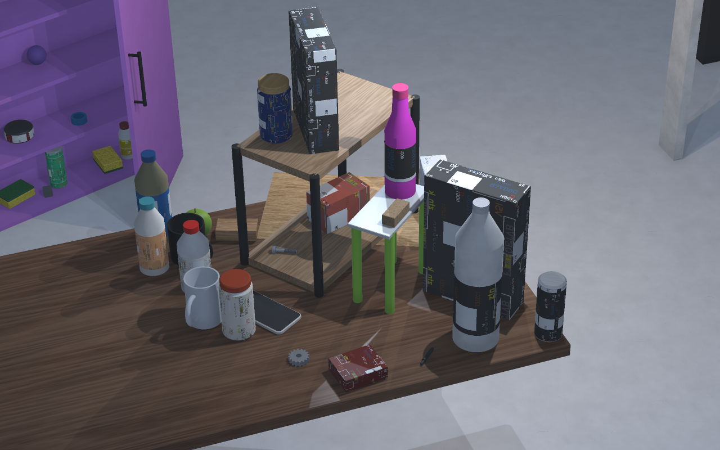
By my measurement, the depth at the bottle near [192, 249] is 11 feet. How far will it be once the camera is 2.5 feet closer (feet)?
8.5
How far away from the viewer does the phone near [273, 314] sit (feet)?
11
